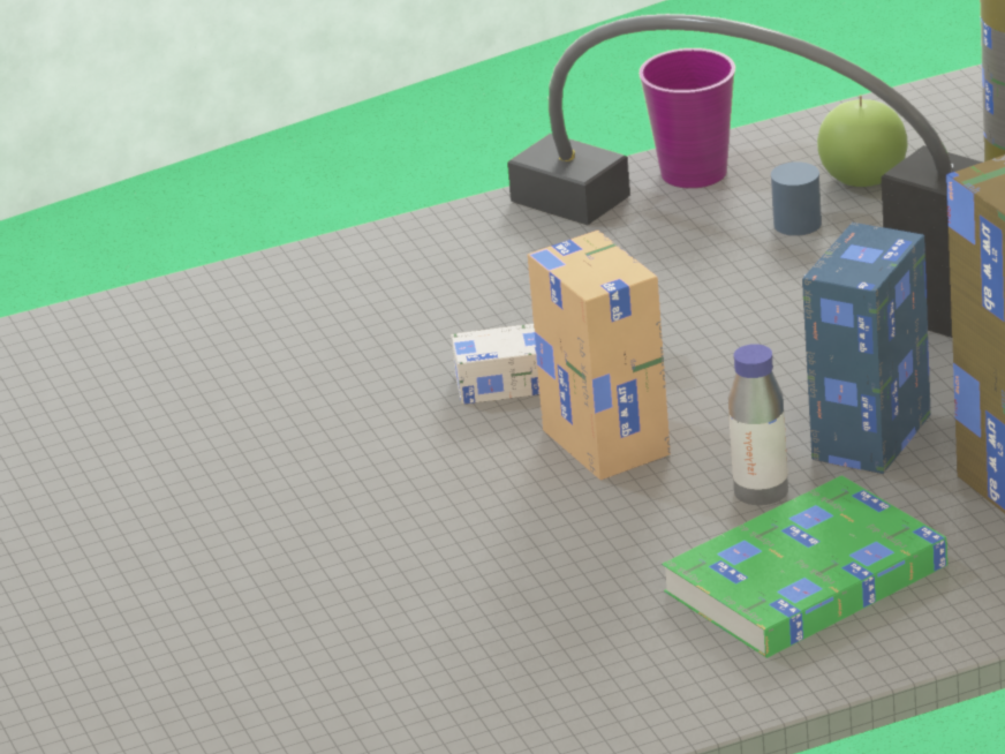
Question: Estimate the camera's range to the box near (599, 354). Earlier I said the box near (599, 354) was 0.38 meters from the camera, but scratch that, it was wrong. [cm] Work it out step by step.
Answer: Physical size ≈ 19.3 cm
Edges: (589, 232), (611, 475)
Size in the image = sqrt((611 - 589)^2 + (475 - 232)^2) = 244 px
Focal length ≈ 4410 px
Distance from the camera = focal length * physical size / size in the image = 4410 * 19.3 / 244 = 348.8 cm
